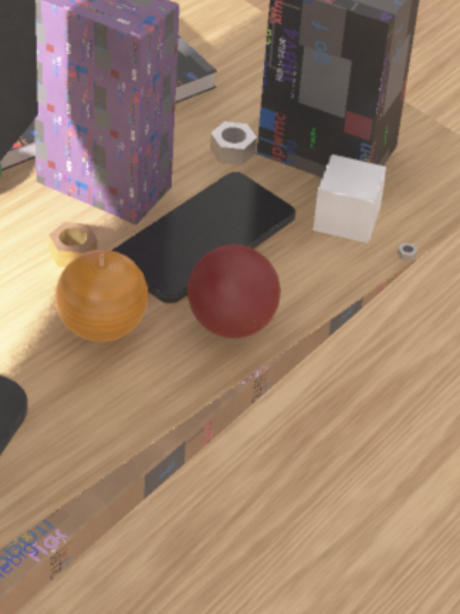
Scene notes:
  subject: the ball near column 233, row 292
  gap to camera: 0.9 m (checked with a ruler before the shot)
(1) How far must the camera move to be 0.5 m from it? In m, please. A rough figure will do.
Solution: 0.4
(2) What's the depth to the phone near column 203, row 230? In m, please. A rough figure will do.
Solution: 1
